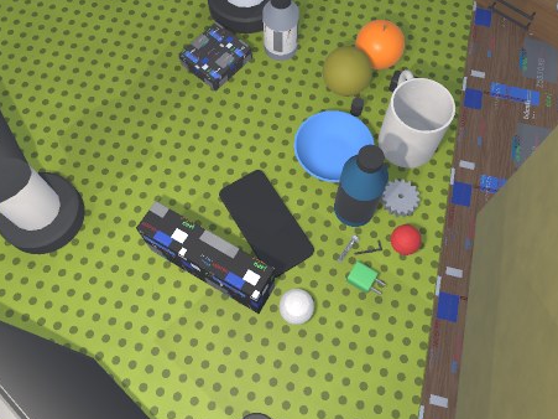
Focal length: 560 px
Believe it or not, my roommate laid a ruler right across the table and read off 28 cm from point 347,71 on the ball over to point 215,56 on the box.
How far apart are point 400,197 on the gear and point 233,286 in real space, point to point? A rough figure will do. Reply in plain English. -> 38 cm
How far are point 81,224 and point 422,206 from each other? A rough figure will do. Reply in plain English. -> 64 cm
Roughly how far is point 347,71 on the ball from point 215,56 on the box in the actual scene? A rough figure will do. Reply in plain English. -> 28 cm
